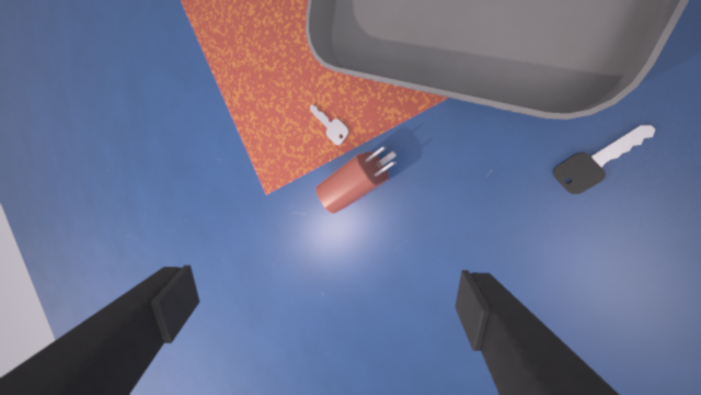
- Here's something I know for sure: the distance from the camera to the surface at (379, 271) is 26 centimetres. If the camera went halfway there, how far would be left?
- It works out to 13 centimetres.
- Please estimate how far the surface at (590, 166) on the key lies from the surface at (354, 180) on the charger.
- 14.2 centimetres
